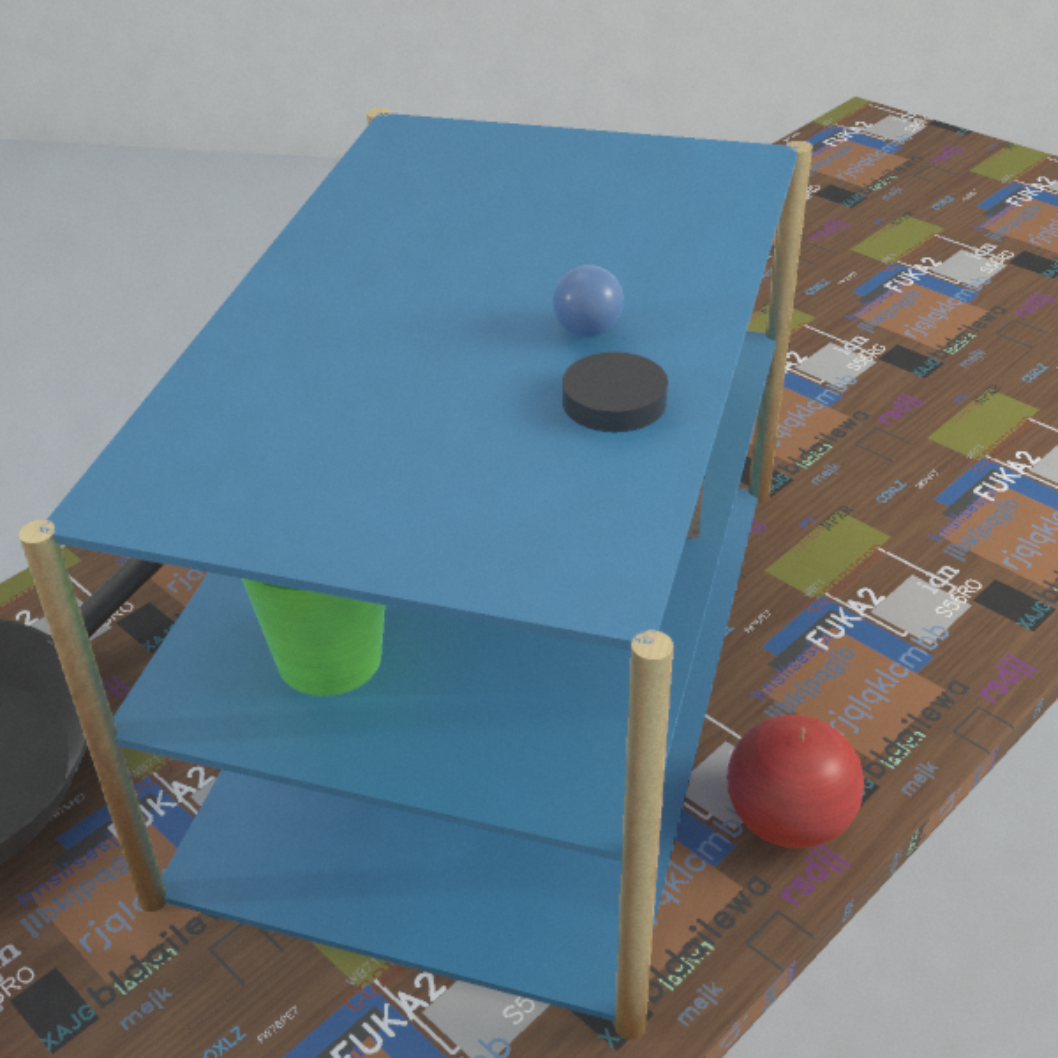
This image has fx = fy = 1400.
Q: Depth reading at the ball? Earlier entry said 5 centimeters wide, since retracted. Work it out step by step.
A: Physical span ≈ 3.8 cm
Opposite edges: (563, 277), (612, 325)
Span in the image = √((612 - 563)² + (325 - 277)²) = 69 px
Depth = focal length · physical span / span in the image = 1400 · 3.8 / 69 = 77.1 cm
